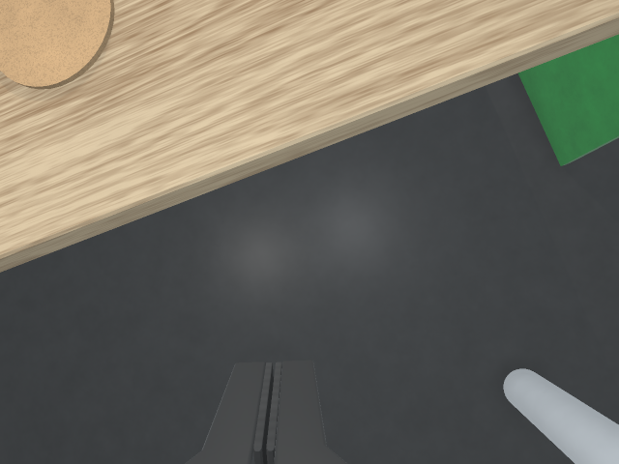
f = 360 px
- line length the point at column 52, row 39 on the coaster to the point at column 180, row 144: 13.3 centimetres
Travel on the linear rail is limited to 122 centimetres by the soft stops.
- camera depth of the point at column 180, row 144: 24.5 centimetres
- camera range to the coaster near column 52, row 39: 26.6 centimetres
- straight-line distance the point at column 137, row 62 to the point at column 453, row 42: 21.4 centimetres
